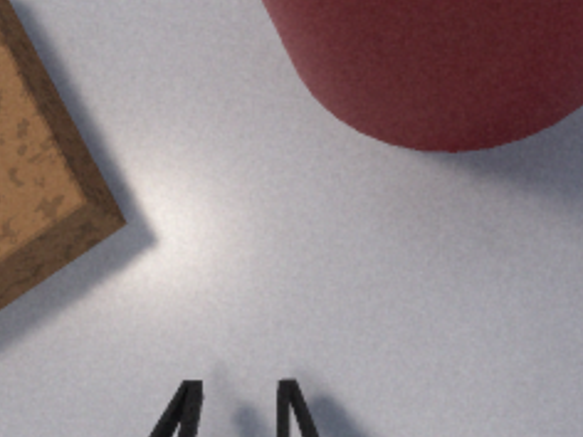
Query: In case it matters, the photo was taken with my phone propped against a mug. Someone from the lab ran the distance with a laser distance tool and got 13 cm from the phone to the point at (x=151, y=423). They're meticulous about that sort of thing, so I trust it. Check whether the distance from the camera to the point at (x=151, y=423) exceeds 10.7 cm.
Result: yes
